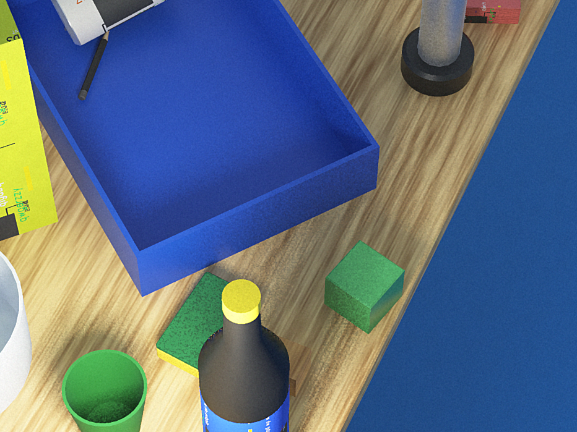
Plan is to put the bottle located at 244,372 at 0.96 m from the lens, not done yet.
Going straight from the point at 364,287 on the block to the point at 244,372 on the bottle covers 0.26 m.
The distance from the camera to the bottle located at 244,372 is 1.47 m.
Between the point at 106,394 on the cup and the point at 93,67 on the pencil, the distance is 0.38 m.
